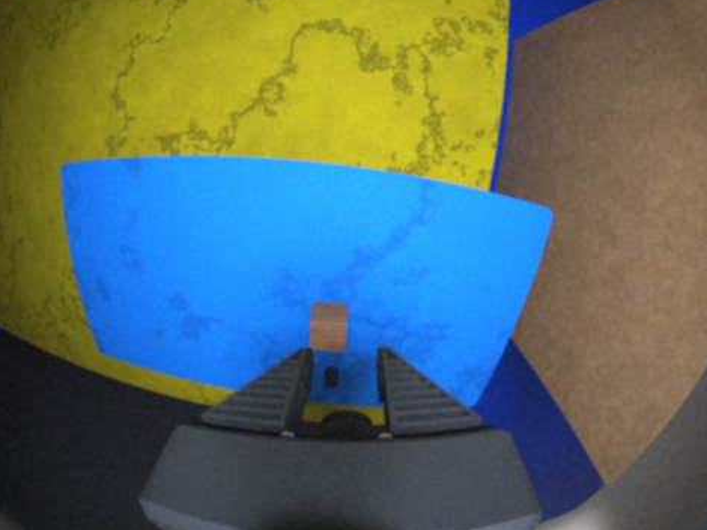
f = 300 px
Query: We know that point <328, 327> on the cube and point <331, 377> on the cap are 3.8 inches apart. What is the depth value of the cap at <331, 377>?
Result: Around 14.7 inches.
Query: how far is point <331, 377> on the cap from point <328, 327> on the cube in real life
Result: 3.8 inches.
